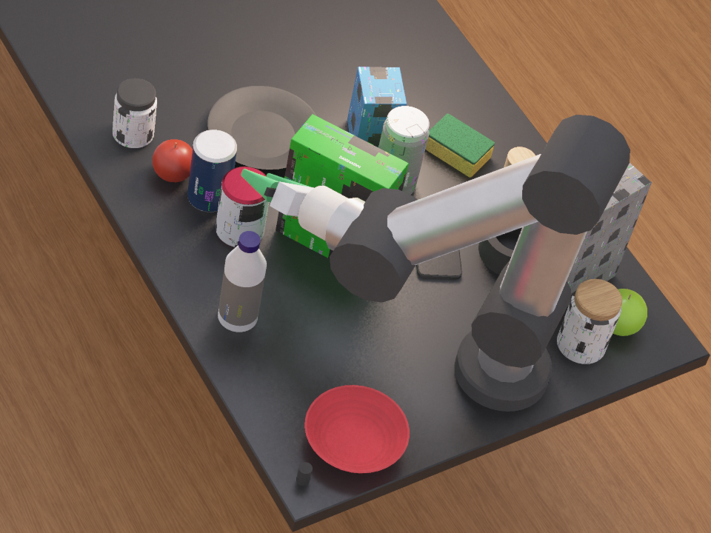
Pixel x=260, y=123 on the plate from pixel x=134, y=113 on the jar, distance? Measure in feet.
~0.7 feet.
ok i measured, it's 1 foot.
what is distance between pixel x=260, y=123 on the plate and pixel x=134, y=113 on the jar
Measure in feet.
1 foot.
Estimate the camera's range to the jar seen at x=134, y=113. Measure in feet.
~13.2 feet.
